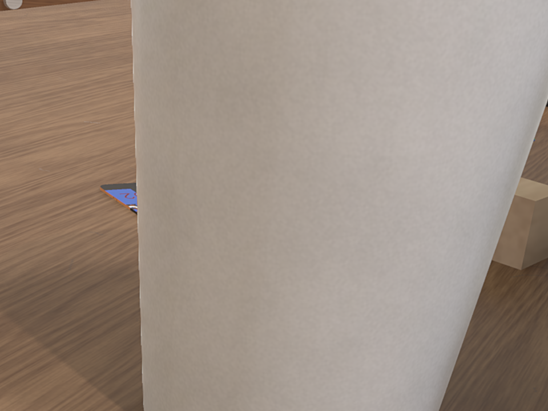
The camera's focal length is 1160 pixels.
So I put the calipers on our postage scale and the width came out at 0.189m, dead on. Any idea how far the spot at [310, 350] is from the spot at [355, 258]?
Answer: About 0.019m.
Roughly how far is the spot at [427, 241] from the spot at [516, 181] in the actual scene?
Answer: About 0.025m.
